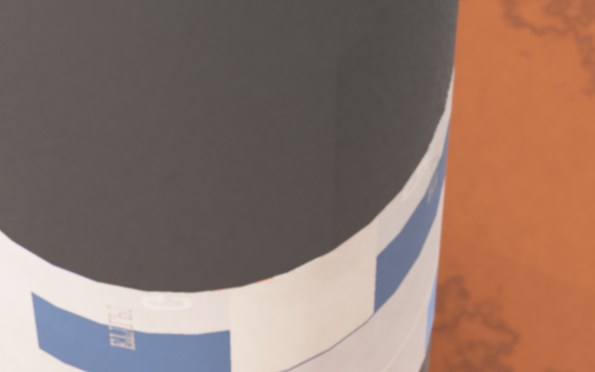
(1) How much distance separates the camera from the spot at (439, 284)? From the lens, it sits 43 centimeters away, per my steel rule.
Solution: 43 centimeters
